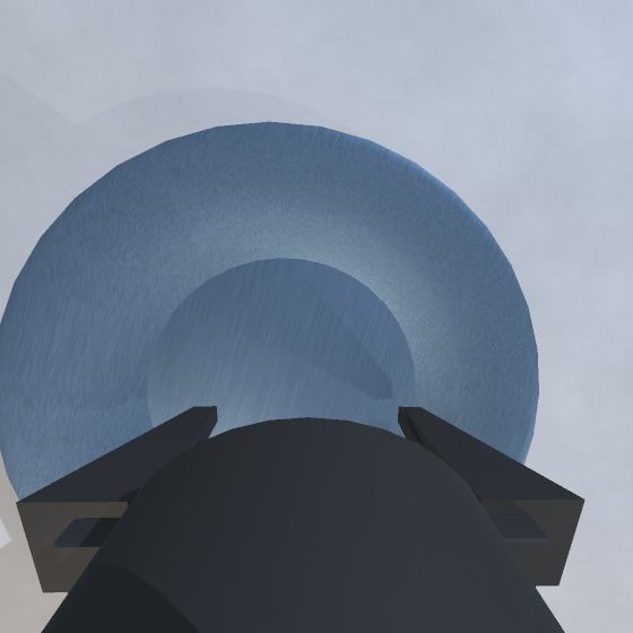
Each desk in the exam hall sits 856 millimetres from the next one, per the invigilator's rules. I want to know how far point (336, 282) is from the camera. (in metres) Roughly 0.114 m
